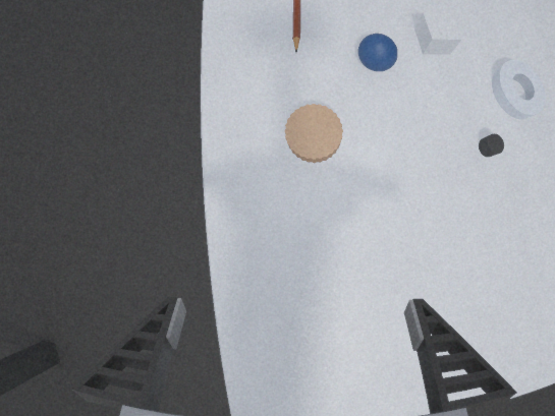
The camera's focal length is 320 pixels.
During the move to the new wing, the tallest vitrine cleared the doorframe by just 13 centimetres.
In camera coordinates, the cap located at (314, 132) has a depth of 28 centimetres.
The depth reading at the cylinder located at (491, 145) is 26 centimetres.
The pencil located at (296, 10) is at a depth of 30 centimetres.
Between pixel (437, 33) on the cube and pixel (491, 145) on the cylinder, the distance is 13 centimetres.
